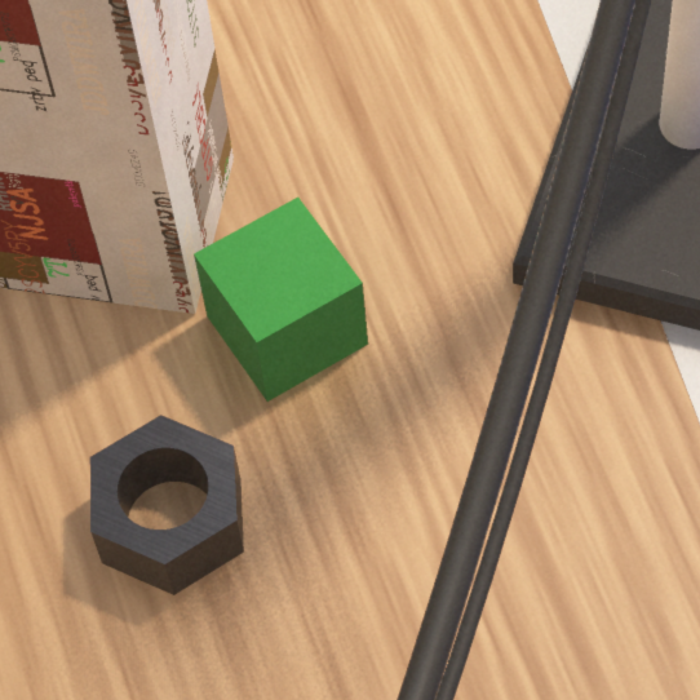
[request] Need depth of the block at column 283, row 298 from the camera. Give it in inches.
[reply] 24.8 inches.
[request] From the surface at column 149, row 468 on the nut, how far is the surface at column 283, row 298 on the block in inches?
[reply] 2.3 inches.
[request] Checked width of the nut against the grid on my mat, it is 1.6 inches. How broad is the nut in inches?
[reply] 1.6 inches.
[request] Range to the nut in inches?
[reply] 25.6 inches.
